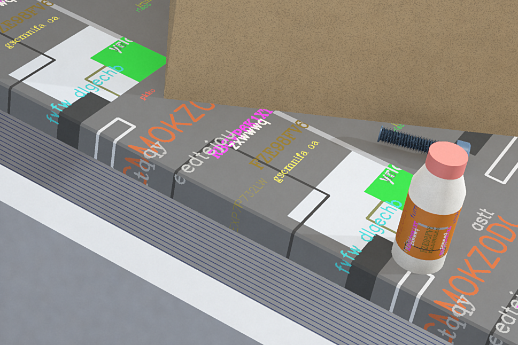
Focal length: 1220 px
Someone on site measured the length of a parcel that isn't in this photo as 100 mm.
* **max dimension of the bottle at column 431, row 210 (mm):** 110
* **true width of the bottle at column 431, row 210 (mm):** 42
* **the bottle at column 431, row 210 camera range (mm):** 919
